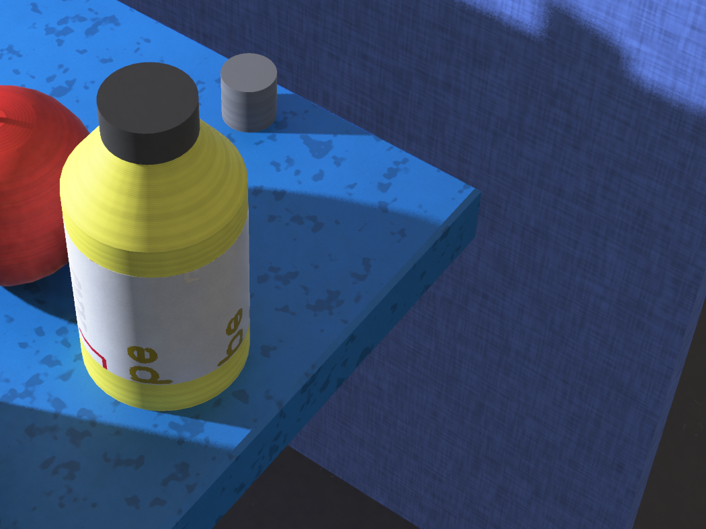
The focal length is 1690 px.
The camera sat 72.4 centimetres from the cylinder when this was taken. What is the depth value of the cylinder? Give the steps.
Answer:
Depth ≈ 72.4 cm (your figure)
Answer: 72.4 cm
